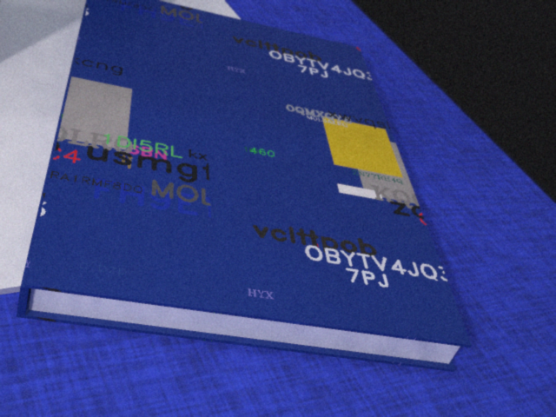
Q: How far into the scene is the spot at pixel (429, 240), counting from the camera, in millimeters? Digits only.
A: 245
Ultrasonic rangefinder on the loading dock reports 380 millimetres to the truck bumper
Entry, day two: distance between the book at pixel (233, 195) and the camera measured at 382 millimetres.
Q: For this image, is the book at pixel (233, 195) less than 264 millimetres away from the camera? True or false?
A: false
